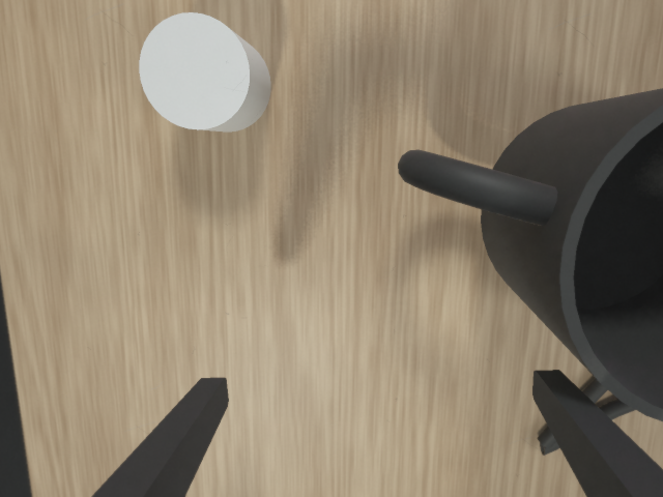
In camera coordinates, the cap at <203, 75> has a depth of 14.9 cm.
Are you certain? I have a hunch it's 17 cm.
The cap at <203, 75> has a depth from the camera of 14.9 cm.
